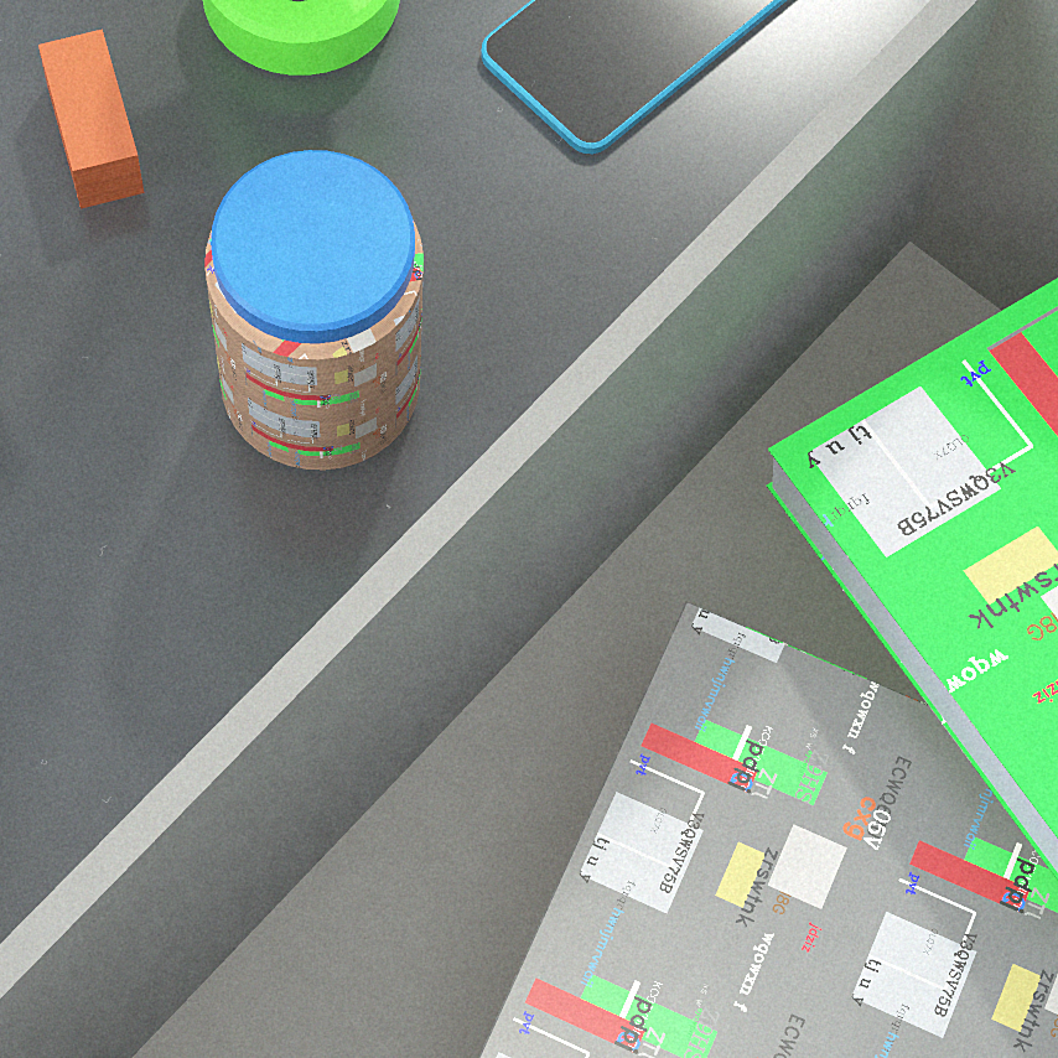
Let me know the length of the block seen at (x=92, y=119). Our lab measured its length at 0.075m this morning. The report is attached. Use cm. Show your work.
True size = 7.5 cm (from the question)
No estimate is needed, so the answer is 7.5 cm.
